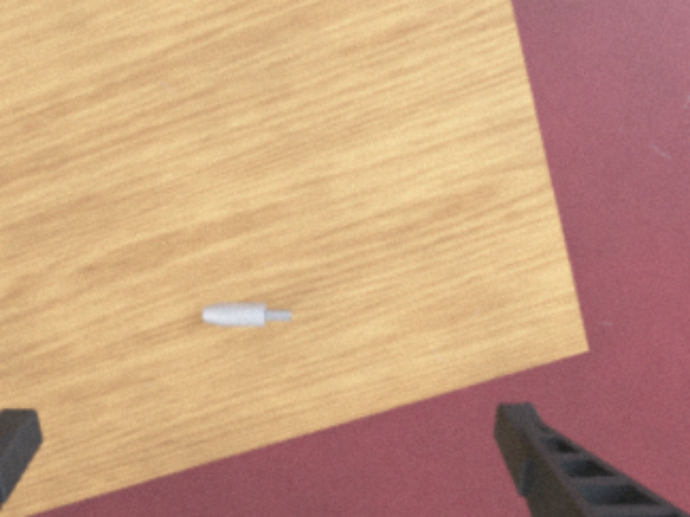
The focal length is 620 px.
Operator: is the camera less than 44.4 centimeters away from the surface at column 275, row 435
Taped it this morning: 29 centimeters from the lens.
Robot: Yes.
